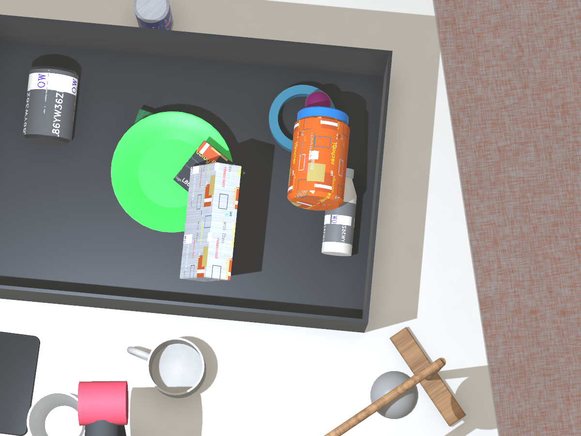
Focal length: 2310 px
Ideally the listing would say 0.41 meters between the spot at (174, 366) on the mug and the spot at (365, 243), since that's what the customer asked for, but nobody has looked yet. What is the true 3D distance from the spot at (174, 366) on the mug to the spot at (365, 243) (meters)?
0.34 meters.
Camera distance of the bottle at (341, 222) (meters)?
3.47 meters.
